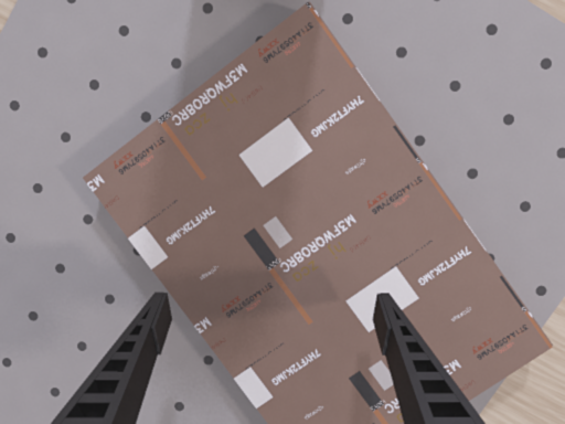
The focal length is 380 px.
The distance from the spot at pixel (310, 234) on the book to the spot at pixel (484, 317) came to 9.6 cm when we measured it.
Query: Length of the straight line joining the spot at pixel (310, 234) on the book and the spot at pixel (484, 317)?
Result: 9.6 cm
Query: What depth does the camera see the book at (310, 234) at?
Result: approx. 19 cm
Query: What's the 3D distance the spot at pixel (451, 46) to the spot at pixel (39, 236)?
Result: approx. 24.4 cm
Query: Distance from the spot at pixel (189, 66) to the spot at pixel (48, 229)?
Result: approx. 11.9 cm
